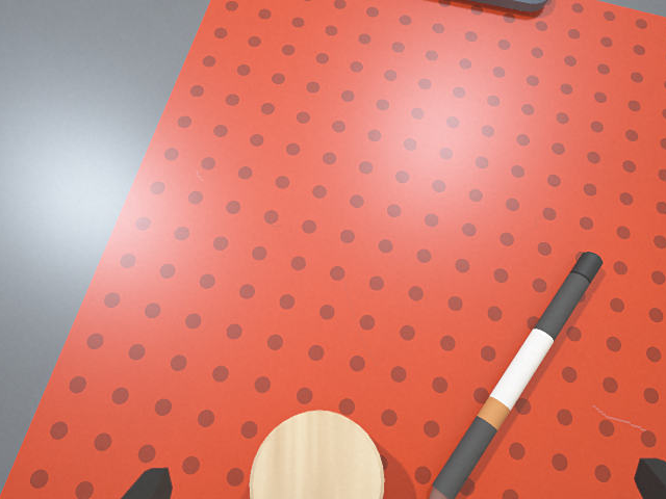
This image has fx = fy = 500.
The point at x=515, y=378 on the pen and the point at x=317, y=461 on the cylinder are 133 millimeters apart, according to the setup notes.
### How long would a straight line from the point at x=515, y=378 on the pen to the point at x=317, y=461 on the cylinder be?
133 millimeters

